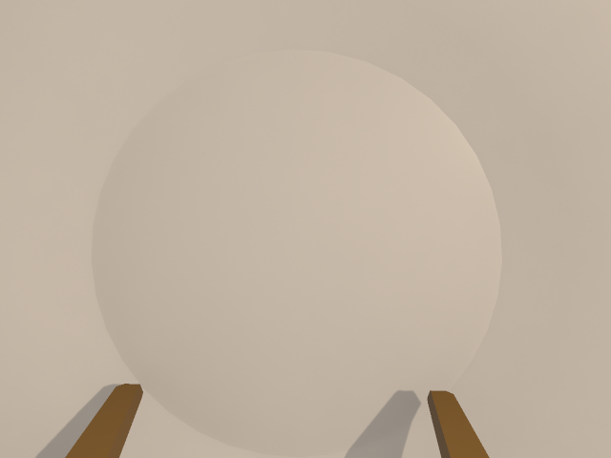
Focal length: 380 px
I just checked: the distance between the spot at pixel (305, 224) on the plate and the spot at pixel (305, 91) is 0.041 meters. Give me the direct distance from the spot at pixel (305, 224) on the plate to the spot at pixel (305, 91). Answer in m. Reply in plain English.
I'll go with the given 0.041 meters.
